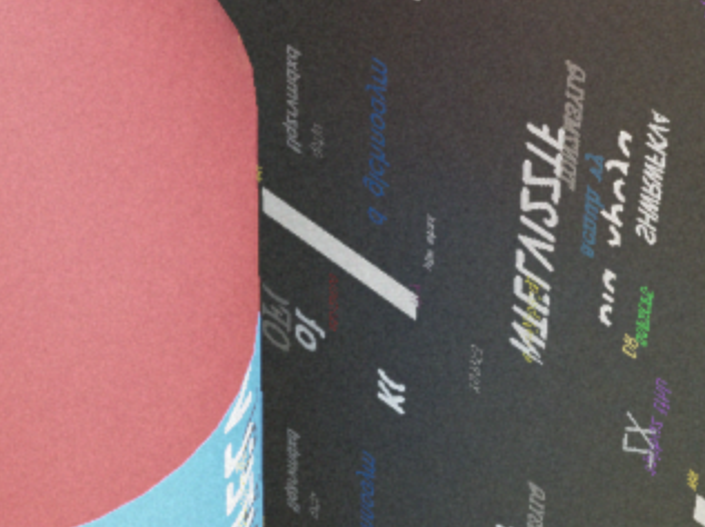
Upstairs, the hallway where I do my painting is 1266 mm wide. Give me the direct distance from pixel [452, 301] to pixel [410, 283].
8 mm

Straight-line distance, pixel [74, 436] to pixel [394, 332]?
74 mm

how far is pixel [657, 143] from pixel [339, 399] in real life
97 mm

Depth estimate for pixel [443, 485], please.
416 mm

